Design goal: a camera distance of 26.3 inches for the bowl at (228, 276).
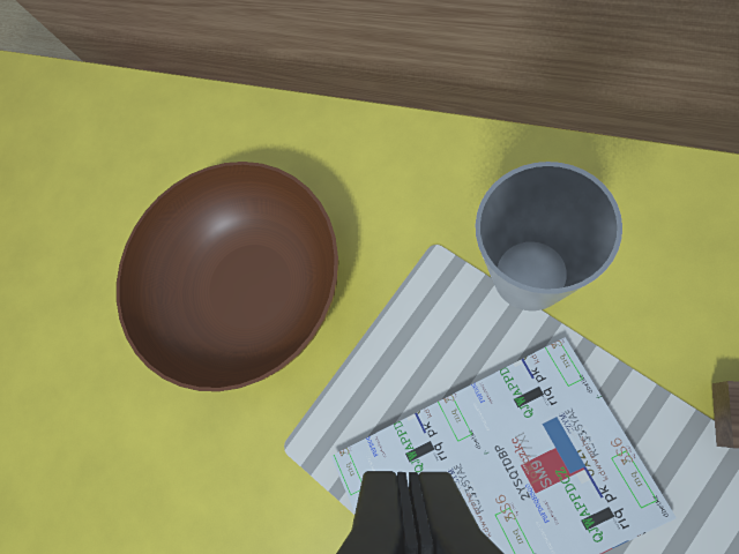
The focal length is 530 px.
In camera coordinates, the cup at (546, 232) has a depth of 16.2 inches.
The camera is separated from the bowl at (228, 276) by 19 inches.
